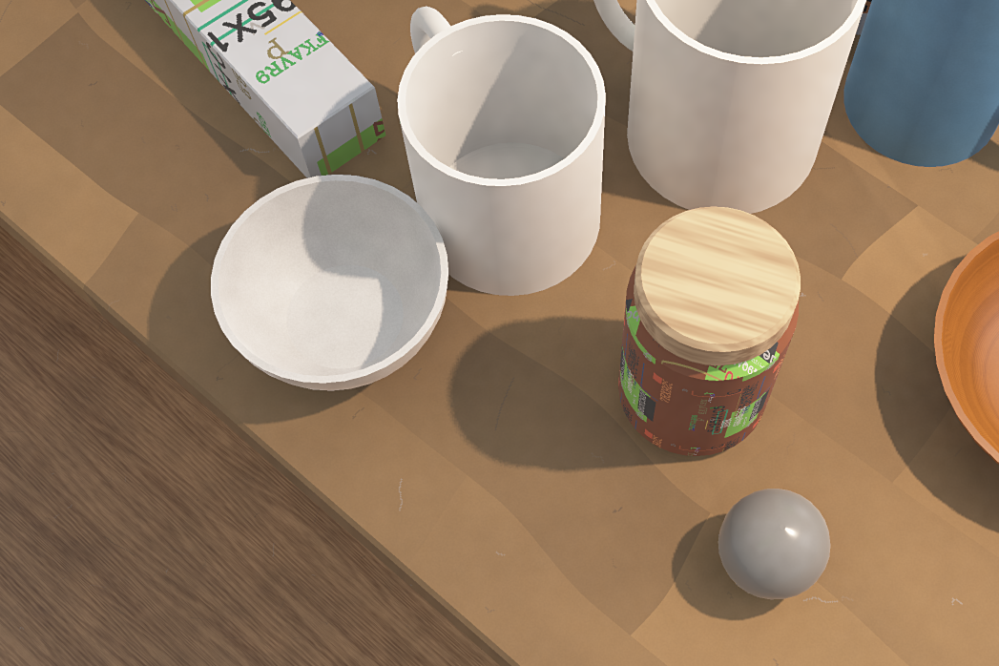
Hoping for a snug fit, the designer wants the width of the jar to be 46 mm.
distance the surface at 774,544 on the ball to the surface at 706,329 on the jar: 88 mm
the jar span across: 60 mm
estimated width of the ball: 41 mm
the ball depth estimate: 453 mm
